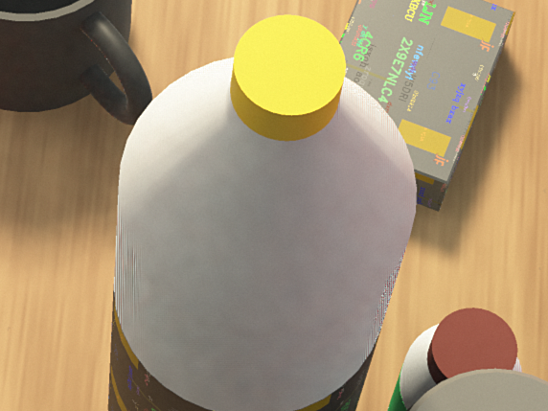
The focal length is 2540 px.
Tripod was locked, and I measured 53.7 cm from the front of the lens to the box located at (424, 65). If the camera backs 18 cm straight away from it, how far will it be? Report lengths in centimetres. 71.7 cm
